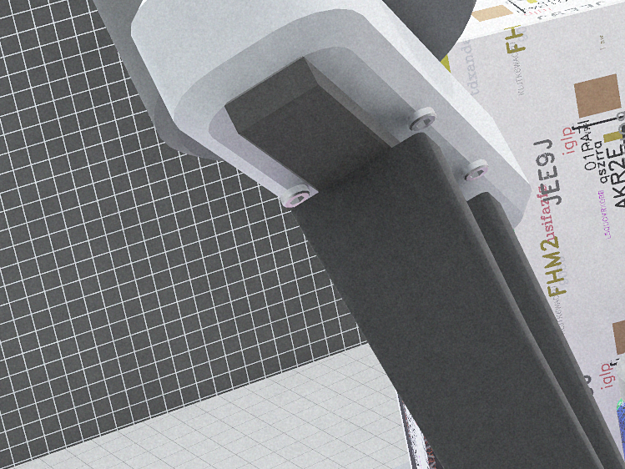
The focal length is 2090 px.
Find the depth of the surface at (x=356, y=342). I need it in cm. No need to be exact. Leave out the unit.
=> 332
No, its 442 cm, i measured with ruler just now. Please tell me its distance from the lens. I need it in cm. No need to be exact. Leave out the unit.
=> 442
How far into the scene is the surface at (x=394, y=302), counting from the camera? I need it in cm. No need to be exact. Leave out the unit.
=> 44
